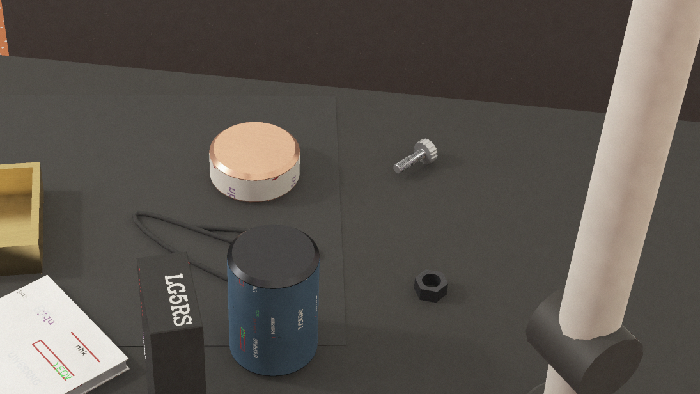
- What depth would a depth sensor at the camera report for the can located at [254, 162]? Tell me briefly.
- I'd say 142.2 cm.
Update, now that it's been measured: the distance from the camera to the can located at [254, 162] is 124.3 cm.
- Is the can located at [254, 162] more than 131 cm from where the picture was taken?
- No.
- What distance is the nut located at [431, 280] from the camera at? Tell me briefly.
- The depth is 118.4 cm.
